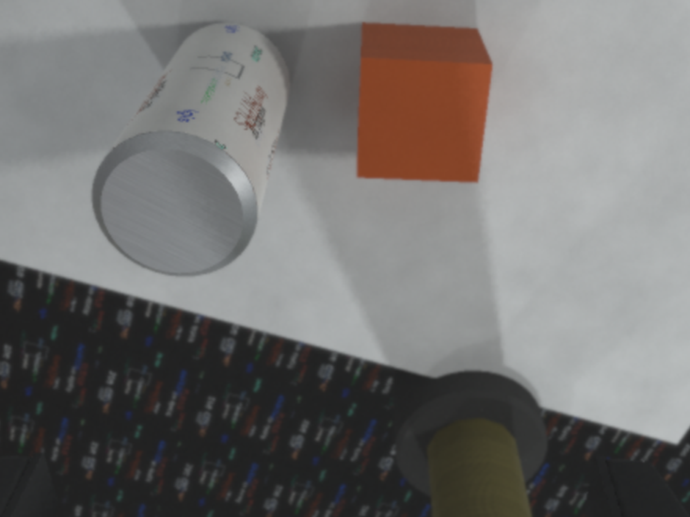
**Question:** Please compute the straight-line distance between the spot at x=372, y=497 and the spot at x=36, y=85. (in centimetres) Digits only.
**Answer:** 155.2

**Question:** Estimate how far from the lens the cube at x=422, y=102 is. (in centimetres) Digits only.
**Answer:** 32.6

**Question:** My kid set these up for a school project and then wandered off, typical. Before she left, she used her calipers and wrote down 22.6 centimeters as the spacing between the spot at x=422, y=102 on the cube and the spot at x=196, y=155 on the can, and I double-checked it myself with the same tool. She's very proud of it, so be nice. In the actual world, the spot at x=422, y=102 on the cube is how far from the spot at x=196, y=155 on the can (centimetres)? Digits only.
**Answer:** 22.6

